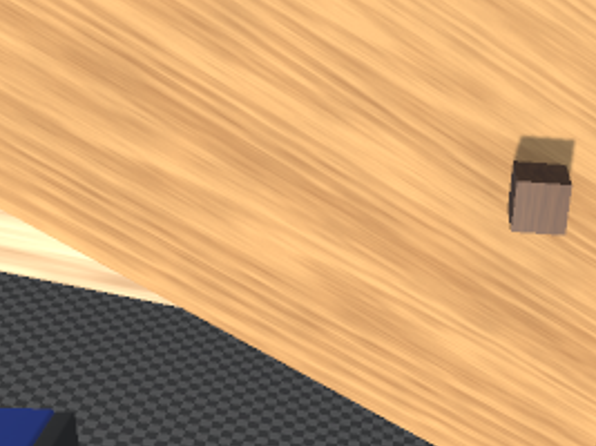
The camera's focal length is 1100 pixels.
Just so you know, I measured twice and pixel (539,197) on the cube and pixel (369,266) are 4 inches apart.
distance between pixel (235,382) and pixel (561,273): 24 inches
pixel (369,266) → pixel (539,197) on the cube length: 4 inches
